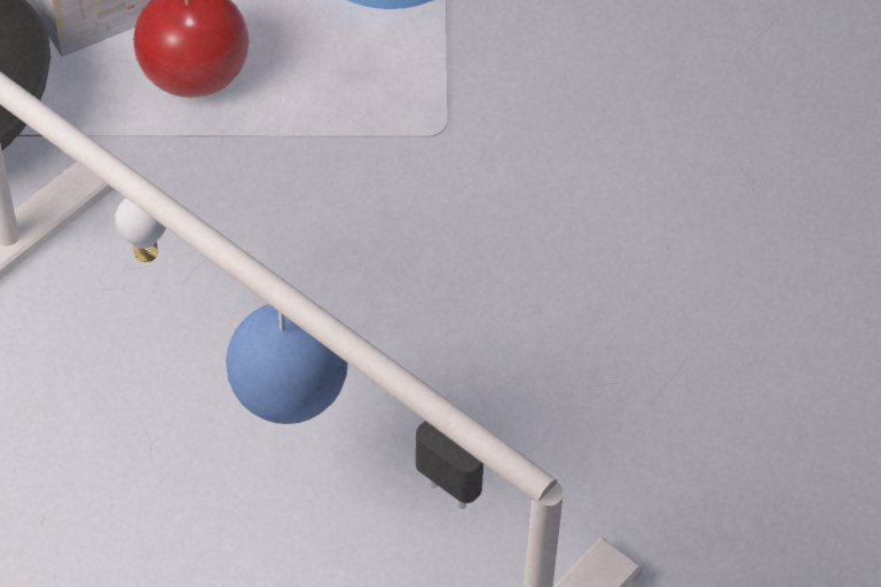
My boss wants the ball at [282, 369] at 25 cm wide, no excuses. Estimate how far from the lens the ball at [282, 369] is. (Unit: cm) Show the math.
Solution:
Real size ≈ 6.3 cm
Edges: (232, 337), (326, 407)
Apparent size = √((326 − 232)² + (407 − 337)²) = 117 px
Focal length ≈ 2150 px
Distance = focal length × real size ÷ apparent size = 2150 × 6.3 ÷ 117 = 115.8 cm
